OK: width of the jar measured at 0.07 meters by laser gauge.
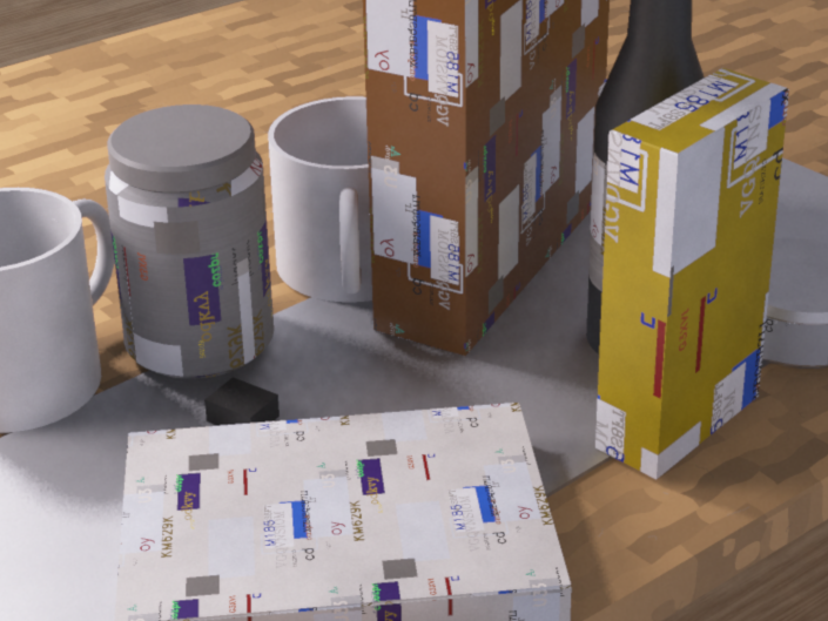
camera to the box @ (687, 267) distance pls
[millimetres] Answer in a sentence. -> The camera is 640 millimeters from the box @ (687, 267).
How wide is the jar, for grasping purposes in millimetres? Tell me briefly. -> 70 millimeters
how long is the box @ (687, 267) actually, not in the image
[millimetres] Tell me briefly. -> 167 millimeters.
